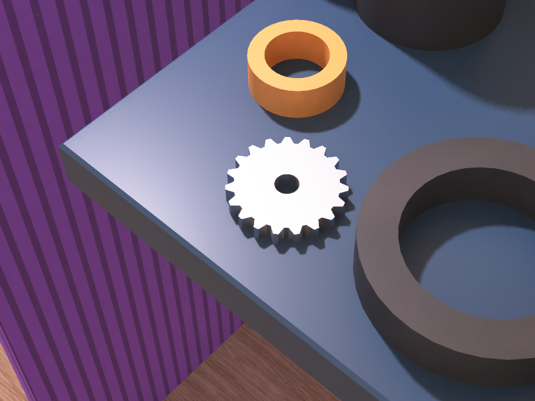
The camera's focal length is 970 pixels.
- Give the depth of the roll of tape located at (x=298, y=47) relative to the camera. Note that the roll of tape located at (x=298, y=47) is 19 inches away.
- 19 inches
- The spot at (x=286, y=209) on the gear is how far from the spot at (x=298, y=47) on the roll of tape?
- Approximately 3.9 inches
